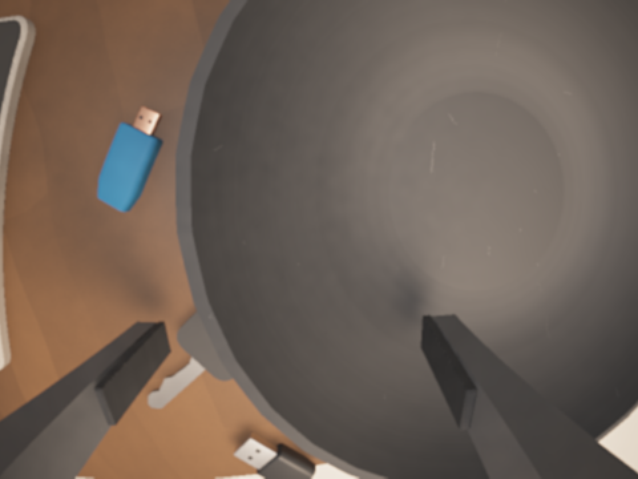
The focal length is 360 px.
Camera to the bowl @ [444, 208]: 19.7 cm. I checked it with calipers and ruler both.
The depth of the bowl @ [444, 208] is 19.7 cm.
